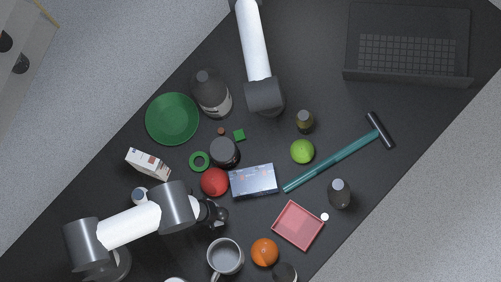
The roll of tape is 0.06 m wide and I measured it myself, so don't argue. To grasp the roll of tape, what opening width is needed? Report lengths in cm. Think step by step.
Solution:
Physical size ≈ 6.0 cm (given)
So the width is 6.0 cm.
